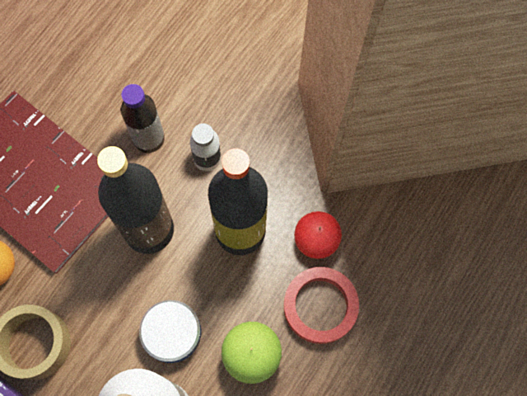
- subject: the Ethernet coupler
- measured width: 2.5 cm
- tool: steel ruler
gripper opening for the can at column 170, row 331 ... 8.4 cm.
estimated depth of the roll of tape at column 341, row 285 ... 105 cm.
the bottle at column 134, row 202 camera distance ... 88.6 cm.
